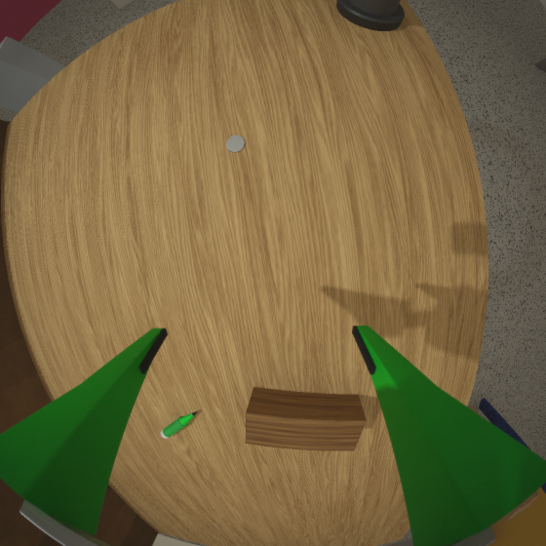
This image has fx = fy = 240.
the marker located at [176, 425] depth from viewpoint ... 281 millimeters
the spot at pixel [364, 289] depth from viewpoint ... 238 millimeters
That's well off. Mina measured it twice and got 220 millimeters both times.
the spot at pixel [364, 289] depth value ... 220 millimeters
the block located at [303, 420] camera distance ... 201 millimeters
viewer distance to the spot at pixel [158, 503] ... 351 millimeters
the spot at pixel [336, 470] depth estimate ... 267 millimeters
